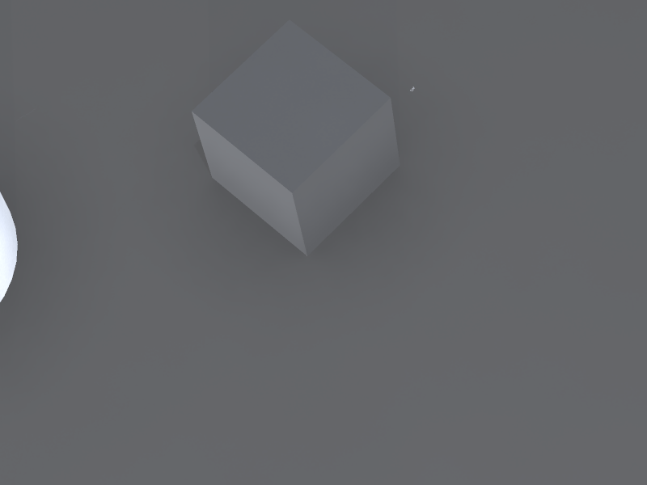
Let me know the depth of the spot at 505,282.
Roughly 69.1 cm
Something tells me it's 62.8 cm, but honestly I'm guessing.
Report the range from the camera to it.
Roughly 69.1 cm
